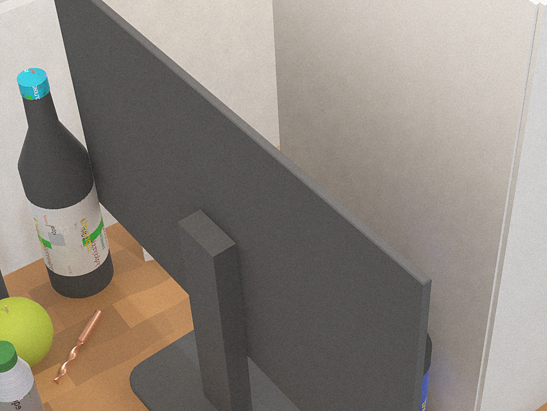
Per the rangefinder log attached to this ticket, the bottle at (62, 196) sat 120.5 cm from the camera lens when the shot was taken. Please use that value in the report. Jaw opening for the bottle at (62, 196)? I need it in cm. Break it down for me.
Distance from the camera = 120.5 cm (from the question)
Endpoints: (24, 192), (92, 173)
Span in pixels = sqrt((92 - 24)^2 + (192 - 173)^2) = 71 px
Focal length ≈ 1120 px
Physical span = distance from the camera * span in pixels / focal length = 120.5 * 71 / 1120 = 7.6 cm
